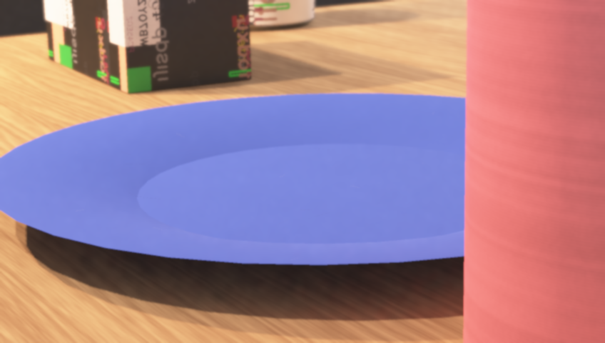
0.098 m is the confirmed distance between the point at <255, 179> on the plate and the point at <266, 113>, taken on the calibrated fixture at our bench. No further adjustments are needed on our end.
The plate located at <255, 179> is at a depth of 0.553 m.
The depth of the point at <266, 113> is 0.645 m.
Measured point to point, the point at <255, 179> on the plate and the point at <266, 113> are 0.098 m apart.
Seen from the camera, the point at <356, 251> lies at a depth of 0.416 m.
